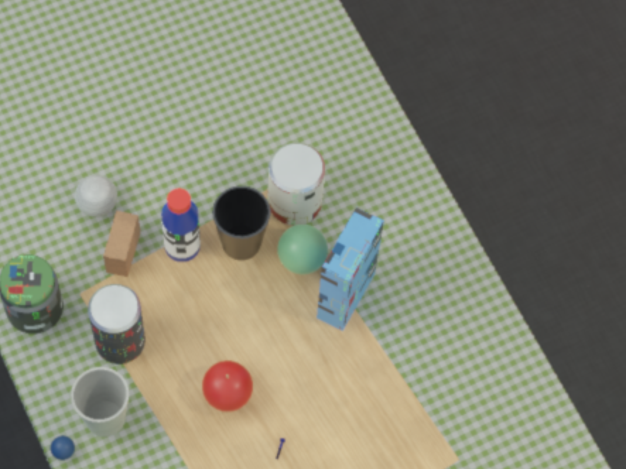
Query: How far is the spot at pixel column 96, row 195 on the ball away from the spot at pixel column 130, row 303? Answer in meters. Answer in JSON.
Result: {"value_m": 0.2}
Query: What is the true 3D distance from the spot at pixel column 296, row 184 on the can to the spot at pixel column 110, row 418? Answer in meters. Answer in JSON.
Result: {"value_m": 0.4}
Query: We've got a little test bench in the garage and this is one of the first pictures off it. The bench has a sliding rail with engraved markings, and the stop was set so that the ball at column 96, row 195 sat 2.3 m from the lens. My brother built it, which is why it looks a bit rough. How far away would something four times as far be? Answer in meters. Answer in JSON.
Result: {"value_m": 9.2}
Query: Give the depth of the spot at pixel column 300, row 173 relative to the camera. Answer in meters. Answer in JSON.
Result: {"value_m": 2.3}
